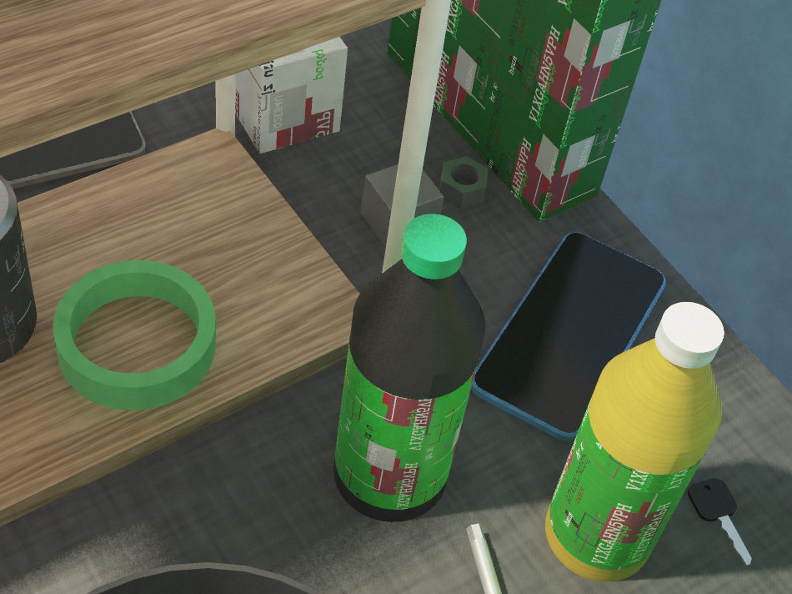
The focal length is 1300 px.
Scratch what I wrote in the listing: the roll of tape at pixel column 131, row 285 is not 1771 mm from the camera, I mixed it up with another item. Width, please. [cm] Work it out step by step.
Depth ≈ 77.6 cm
Edges: (53, 335), (215, 335)
Size in pixels = 215 − 53 = 162 px
Actual size = depth × size in pixels ÷ focal length = 77.6 × 162 ÷ 1300 = 9.7 cm
